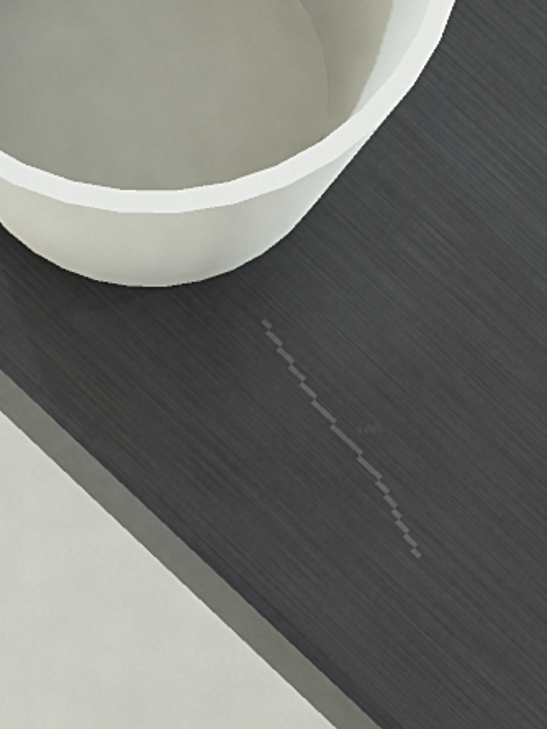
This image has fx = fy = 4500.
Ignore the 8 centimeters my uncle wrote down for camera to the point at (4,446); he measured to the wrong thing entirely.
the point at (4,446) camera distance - 152 centimeters
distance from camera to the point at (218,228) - 60 centimeters
